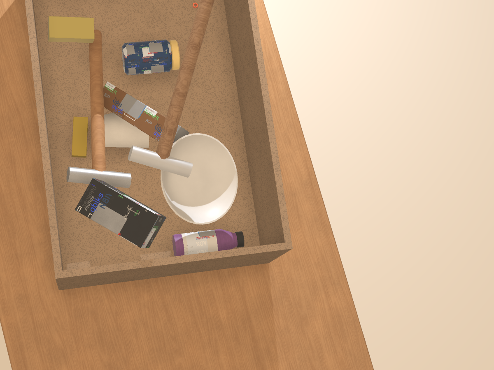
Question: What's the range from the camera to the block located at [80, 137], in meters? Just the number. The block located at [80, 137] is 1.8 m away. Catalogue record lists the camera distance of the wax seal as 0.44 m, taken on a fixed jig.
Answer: 1.8

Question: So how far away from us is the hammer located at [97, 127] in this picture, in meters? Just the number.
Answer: 1.71

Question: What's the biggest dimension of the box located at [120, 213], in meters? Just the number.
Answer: 0.14

